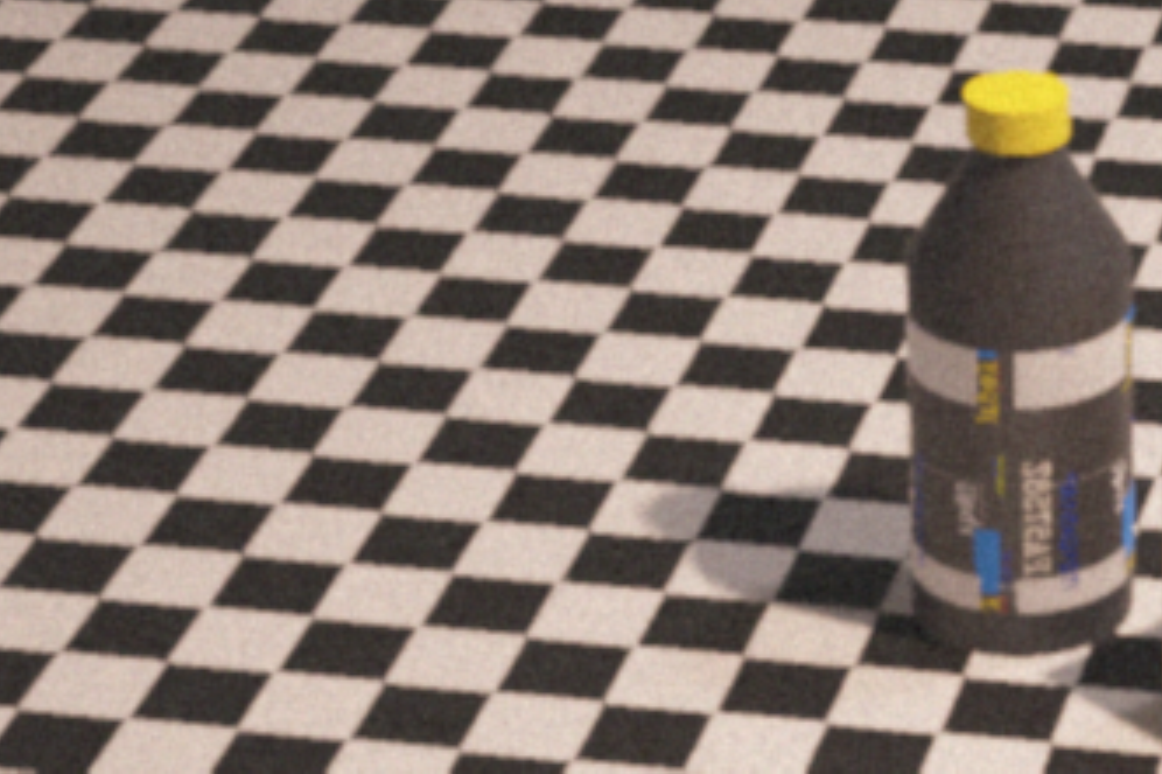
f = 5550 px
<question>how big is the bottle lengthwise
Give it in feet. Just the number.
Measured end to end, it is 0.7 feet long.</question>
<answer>0.7</answer>
